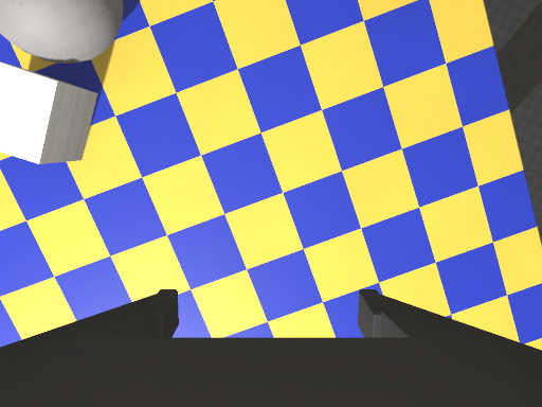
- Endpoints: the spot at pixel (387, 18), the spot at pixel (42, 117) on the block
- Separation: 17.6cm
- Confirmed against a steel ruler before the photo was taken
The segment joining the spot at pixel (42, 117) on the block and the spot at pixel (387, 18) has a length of 17.6cm.
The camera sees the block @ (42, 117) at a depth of 15.5cm.
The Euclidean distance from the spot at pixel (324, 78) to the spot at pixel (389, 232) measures 9.5cm.
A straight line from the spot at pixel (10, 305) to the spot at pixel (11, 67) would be 13.9cm long.
